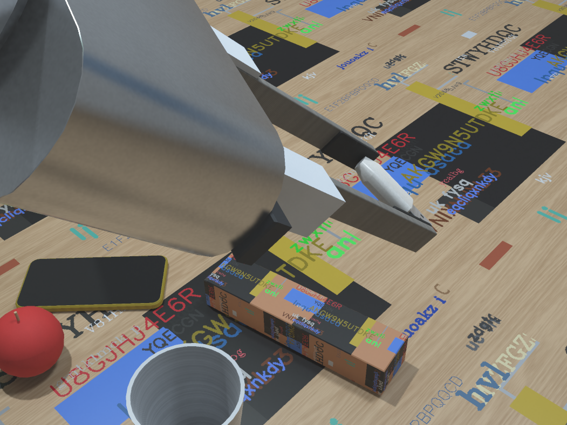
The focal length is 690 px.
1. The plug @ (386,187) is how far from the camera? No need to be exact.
26 centimeters
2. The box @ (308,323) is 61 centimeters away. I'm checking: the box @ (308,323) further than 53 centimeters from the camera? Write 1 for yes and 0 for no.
1
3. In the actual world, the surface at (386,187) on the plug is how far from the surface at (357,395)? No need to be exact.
38 centimeters
